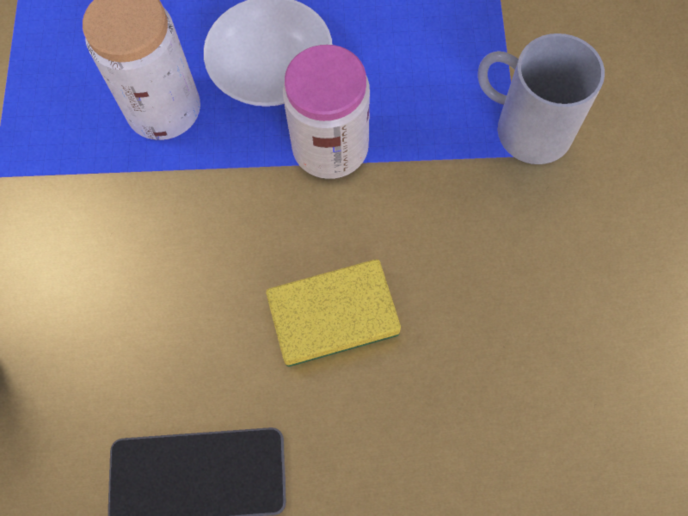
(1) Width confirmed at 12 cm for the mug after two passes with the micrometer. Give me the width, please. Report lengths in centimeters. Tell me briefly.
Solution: Based on your figure, 12 centimetres.
